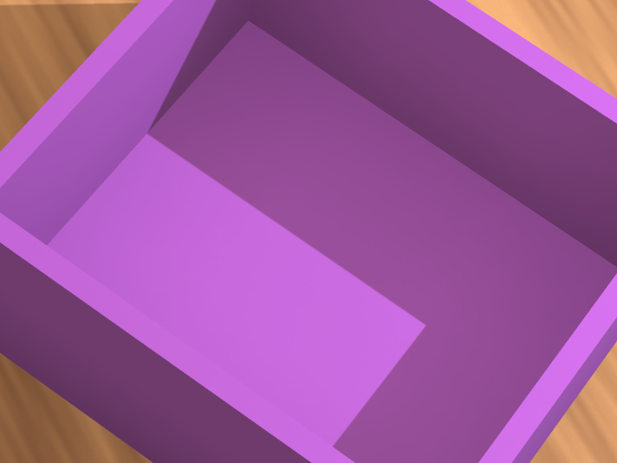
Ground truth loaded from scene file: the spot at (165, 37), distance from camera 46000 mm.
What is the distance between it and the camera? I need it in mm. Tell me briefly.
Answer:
46000 mm can't be right. It looks like about 554 mm.
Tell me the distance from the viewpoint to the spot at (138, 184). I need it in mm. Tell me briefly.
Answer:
Roughly 582 mm from the viewpoint.
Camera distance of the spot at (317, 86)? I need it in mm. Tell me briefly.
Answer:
Maybe 602 mm.
